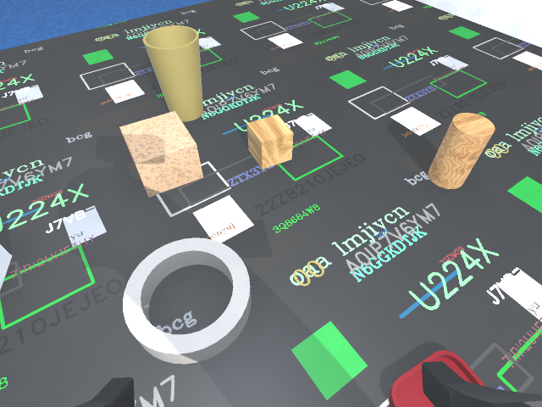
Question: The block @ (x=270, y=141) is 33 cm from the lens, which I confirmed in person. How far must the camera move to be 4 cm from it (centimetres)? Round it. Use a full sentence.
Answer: Going by the figure you gave, it's 29 cm.

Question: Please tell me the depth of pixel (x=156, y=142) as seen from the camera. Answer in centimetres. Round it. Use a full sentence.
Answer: The camera depth at pixel (x=156, y=142) is 31 cm.

